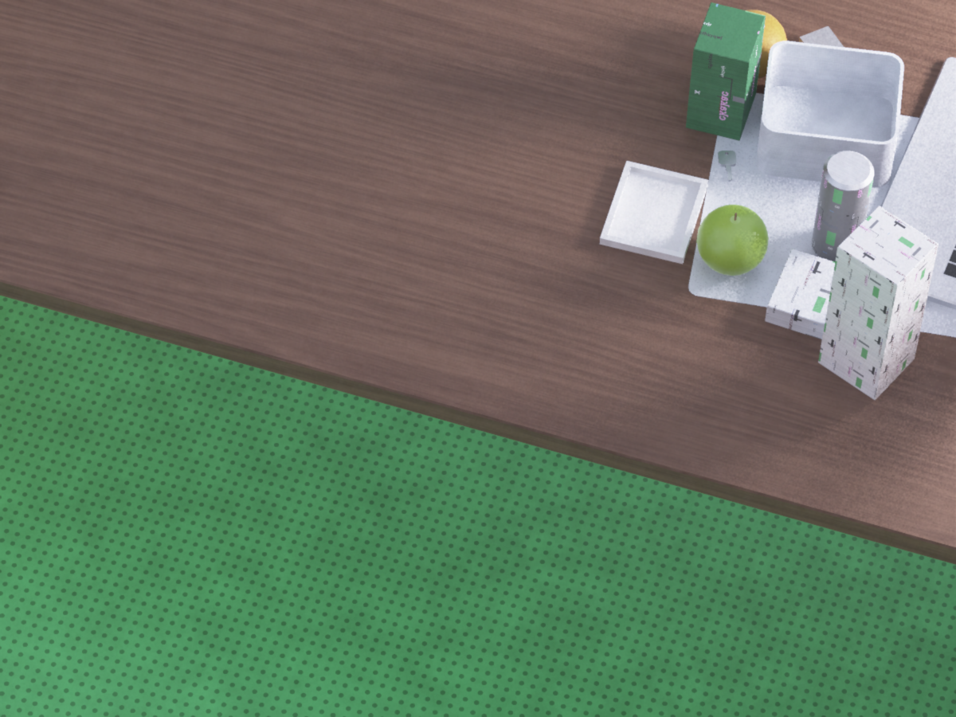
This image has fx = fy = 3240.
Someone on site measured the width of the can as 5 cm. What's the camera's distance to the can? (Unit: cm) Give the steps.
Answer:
True size ≈ 5.0 cm (your figure)
Edge pixels: (817, 202), (866, 210)
Size in the image = √((866 - 817)² + (210 - 202)²) = 50 px
Depth = focal length · true size / size in the image = 3240 · 5.0 / 50 = 324.0 cm
